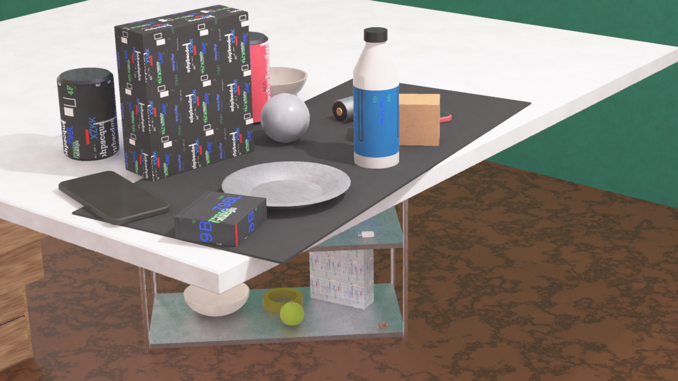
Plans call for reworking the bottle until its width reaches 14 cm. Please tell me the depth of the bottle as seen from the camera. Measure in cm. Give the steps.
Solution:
Physical size: about 5.8 cm
Edges: (353, 97), (398, 97)
Size in pixels = 398 - 353 = 45 px
Focal length: about 1300 px
Depth = focal length * physical size / size in pixels = 1300 * 5.8 / 45 = 167.6 cm
